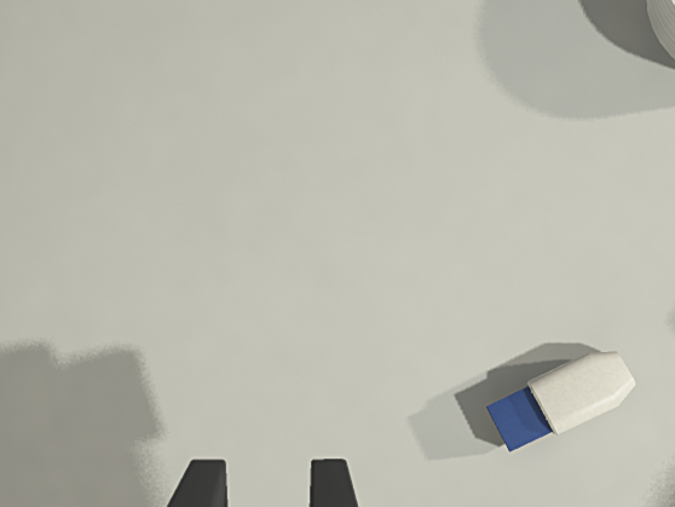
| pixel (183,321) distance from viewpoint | 215 mm |
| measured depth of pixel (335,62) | 222 mm |
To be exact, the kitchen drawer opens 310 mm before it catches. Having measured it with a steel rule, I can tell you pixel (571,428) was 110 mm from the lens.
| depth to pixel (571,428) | 110 mm |
